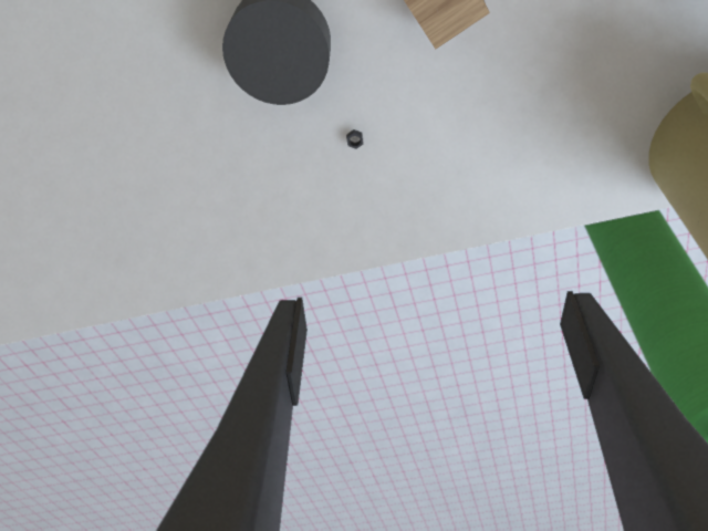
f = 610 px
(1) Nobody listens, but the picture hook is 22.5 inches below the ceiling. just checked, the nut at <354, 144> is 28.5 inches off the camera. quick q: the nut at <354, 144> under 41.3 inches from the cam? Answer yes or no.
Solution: Yes.
